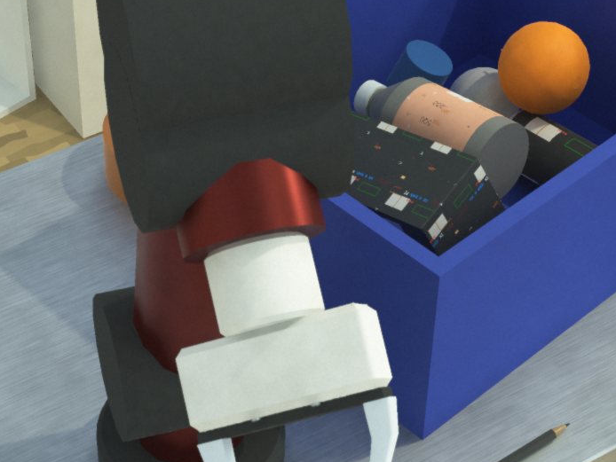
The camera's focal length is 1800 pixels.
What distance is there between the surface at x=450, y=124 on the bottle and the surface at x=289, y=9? 50.1 cm
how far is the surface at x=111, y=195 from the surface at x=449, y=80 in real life 34 cm
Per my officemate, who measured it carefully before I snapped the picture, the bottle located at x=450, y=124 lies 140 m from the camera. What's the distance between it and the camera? That 140 m doesn't fit this picture. I'd estimate 139.3 cm.
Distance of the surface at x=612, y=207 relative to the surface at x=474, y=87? 23 cm
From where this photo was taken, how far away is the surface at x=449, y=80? 165.3 cm
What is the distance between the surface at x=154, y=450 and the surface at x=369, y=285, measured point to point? 19.2 cm
